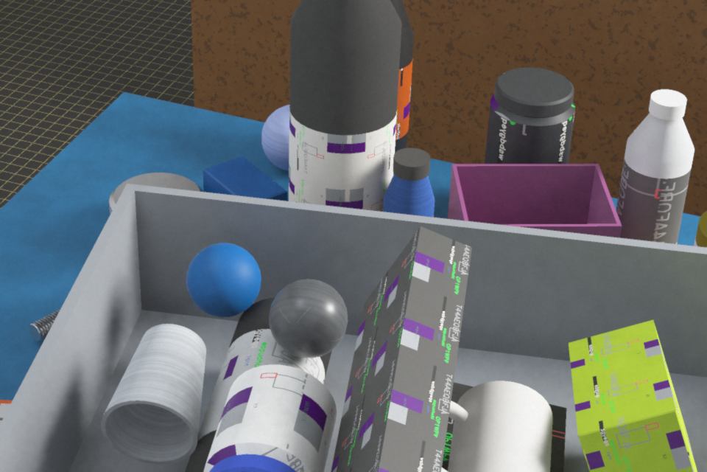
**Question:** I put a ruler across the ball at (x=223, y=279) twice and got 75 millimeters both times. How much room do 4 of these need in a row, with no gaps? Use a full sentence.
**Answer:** That comes to 300 millimeters.

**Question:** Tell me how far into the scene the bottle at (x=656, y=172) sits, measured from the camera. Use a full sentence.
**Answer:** Along the camera's viewing axis, the bottle at (x=656, y=172) is 1696 millimeters out.

